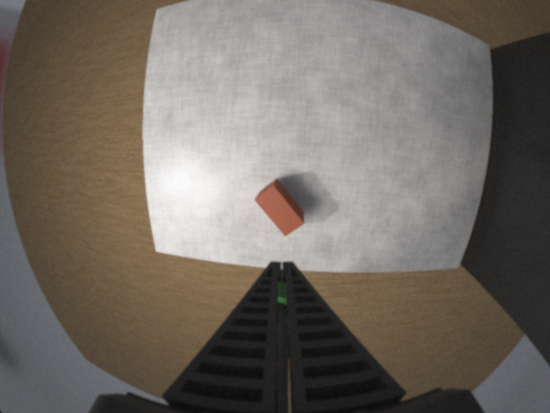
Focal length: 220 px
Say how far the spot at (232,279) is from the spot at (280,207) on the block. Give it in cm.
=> 128.5
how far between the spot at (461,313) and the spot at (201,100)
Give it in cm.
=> 257.9
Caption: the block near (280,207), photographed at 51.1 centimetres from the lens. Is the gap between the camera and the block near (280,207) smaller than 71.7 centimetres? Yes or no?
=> yes
